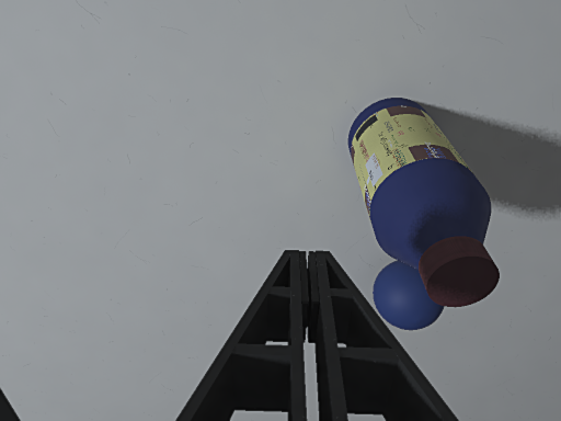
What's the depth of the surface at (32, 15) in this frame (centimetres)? About 24.6 cm
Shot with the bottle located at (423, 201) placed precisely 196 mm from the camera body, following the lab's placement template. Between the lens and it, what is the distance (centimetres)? 19.6 cm
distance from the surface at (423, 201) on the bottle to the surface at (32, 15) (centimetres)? About 24.9 cm
